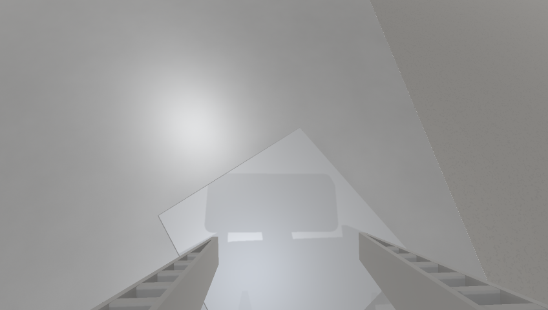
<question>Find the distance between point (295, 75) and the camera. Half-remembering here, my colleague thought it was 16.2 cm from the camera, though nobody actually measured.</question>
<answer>30.1 cm</answer>
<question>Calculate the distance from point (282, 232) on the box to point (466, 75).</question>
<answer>210.7 cm</answer>
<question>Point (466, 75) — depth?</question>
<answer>161.6 cm</answer>
